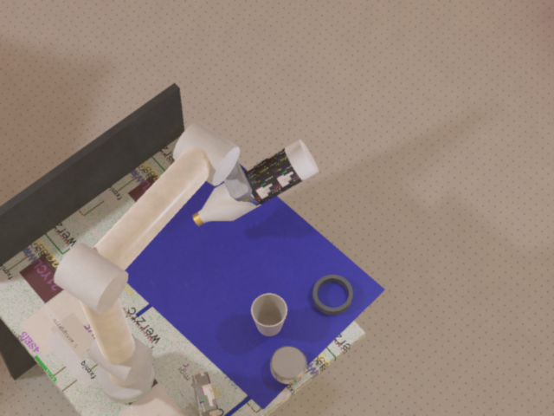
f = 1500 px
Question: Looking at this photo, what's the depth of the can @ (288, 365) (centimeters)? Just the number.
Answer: 349

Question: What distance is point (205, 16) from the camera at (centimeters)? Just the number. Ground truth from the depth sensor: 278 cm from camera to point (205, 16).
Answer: 278

